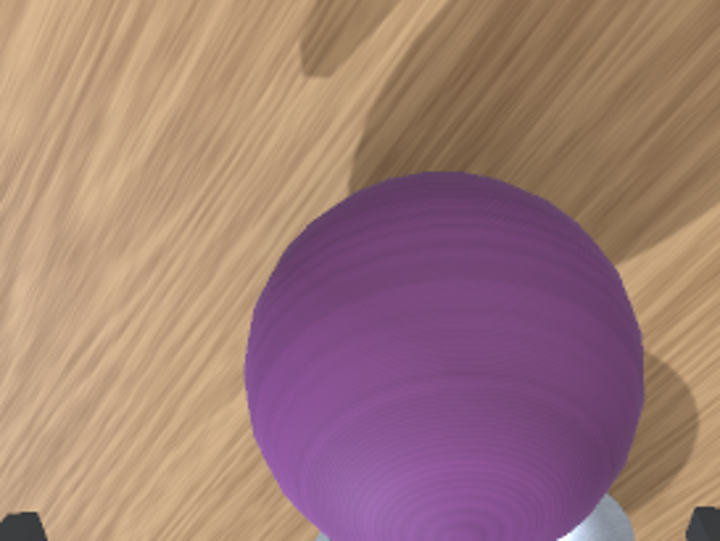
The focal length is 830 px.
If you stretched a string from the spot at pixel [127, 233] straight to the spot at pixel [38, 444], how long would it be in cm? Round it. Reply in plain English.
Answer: Straight-line distance, the spot at pixel [127, 233] to the spot at pixel [38, 444]: 7 cm.
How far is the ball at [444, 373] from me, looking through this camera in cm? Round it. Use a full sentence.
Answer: The range from the camera to the ball at [444, 373] is 11 cm.
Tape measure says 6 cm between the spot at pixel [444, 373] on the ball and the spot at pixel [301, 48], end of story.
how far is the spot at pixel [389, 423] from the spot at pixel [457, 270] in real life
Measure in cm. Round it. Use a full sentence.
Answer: Measured in 3D, the distance from the spot at pixel [457, 270] to the spot at pixel [389, 423] is 2 cm.
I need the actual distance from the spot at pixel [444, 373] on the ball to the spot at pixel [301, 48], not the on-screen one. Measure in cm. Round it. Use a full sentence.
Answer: Measured in 3D, the distance from the spot at pixel [444, 373] on the ball to the spot at pixel [301, 48] is 6 cm.
